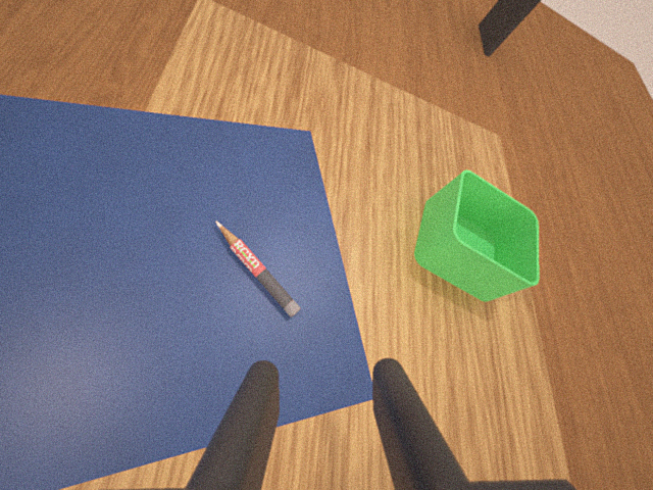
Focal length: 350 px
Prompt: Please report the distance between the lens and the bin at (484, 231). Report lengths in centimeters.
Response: 54 cm

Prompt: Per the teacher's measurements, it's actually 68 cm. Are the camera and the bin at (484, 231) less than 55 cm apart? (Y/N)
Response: N

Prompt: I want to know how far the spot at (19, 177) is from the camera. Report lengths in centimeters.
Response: 39 cm

